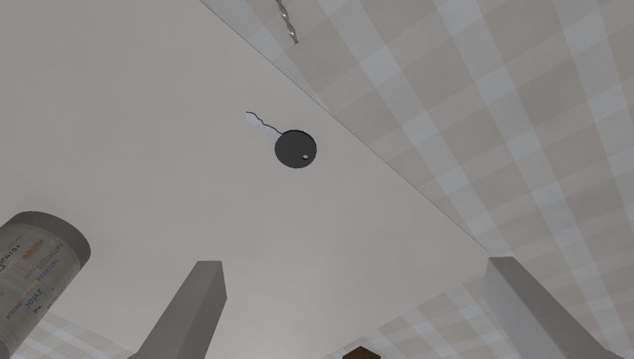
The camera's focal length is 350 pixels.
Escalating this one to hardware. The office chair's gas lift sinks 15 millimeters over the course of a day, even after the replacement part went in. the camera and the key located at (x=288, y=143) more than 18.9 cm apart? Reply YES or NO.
YES
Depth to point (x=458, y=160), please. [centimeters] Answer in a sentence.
It's 22.9 cm away.
